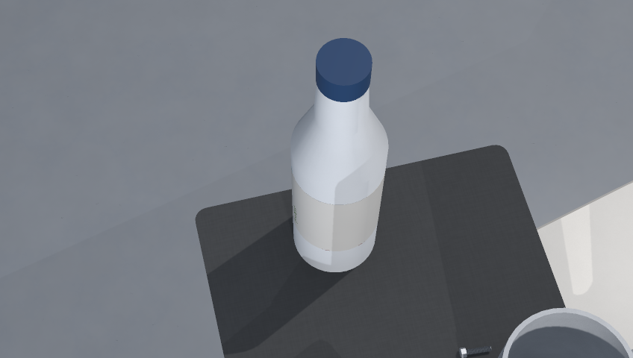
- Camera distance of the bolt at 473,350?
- 71 centimeters
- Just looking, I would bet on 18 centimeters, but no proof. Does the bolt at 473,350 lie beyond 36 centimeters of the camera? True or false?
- true
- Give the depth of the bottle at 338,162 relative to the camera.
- 60 centimeters
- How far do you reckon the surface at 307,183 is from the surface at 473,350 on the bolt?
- 18 centimeters
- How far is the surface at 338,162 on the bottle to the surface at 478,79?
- 96 centimeters
